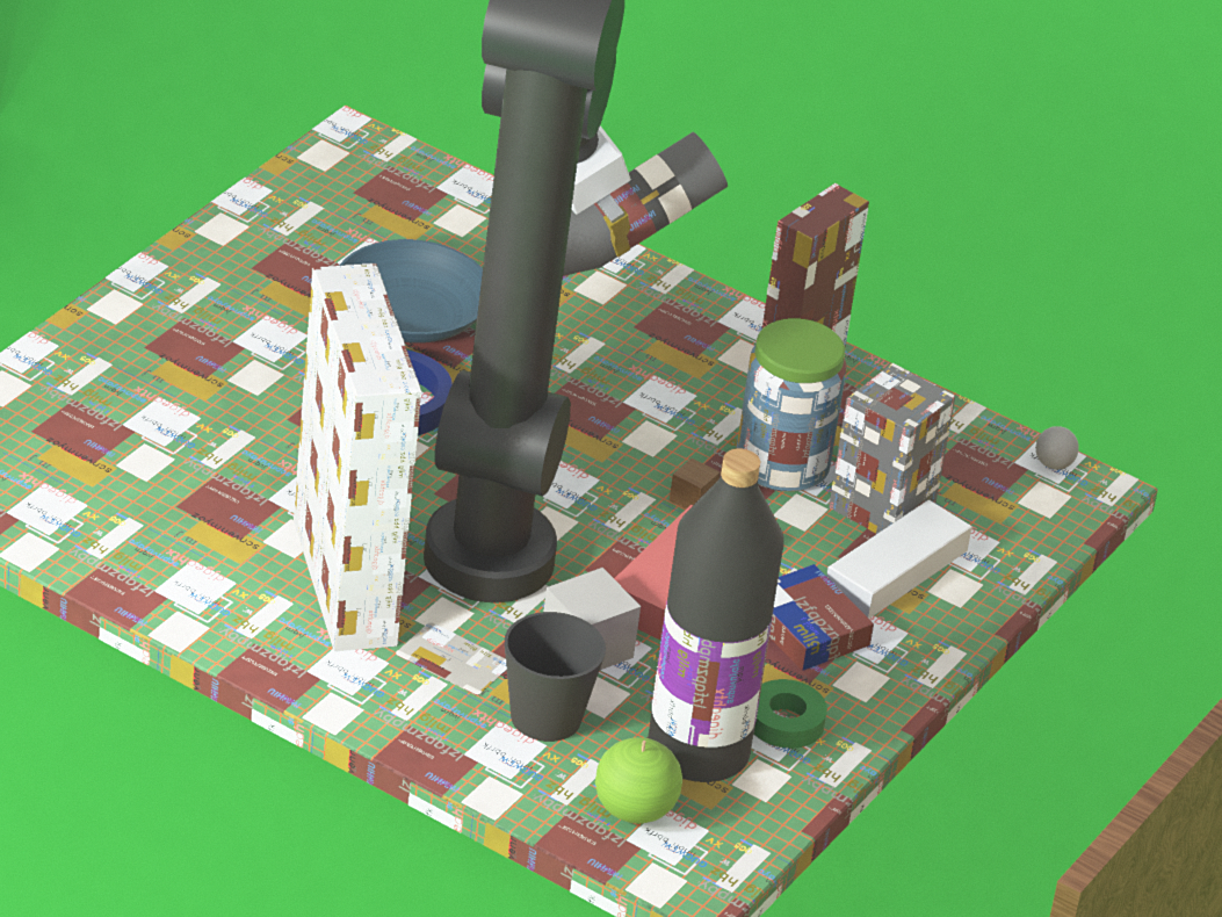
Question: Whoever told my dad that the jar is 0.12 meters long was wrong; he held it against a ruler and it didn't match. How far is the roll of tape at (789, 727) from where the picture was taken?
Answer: About 3.99 meters.

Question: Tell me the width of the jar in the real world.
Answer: About 0.09 meters.

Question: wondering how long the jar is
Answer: About 0.16 meters.

